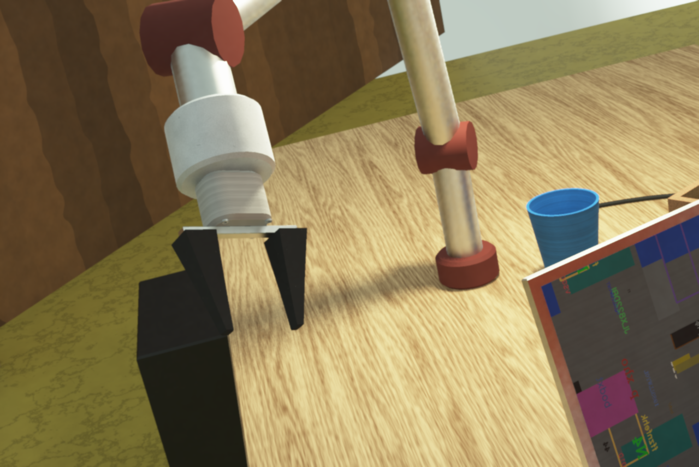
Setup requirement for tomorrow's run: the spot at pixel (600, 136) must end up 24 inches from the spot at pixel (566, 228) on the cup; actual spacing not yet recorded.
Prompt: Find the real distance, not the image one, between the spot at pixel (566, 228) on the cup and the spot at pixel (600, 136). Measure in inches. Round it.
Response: 21 inches

